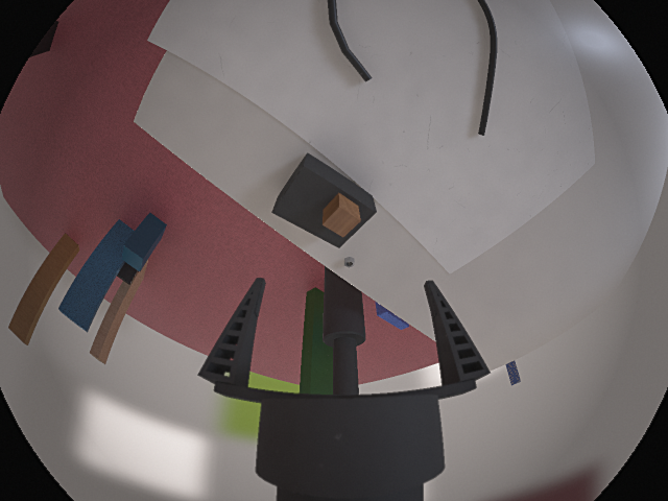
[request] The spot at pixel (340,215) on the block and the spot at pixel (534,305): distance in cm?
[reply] 63.6
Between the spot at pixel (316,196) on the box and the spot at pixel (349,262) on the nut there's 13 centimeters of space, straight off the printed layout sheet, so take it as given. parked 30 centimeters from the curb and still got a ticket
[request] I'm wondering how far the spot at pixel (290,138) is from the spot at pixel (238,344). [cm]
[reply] 17.3
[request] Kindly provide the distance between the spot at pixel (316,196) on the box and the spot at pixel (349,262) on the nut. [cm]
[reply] 13
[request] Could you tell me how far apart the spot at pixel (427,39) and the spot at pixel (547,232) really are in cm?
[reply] 35
